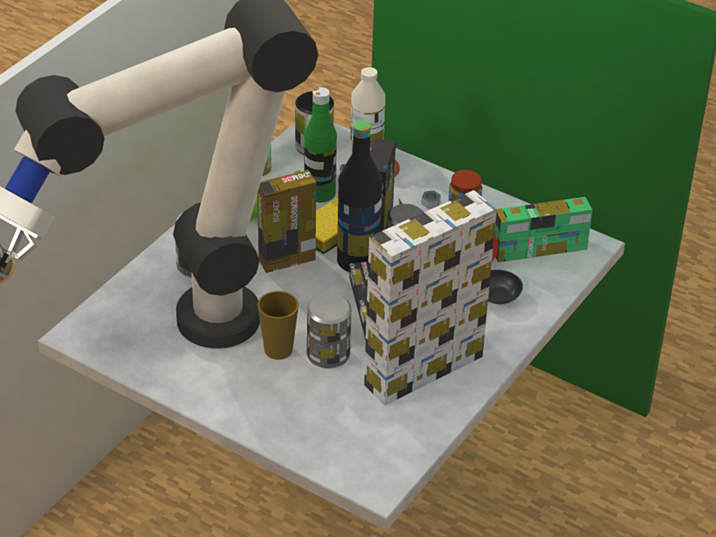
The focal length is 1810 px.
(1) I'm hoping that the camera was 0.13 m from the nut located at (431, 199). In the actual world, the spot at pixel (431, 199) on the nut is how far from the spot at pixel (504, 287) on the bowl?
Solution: The direct distance between the spot at pixel (431, 199) on the nut and the spot at pixel (504, 287) on the bowl works out to 0.26 m.
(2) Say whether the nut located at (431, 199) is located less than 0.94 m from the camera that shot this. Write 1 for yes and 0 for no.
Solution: 0
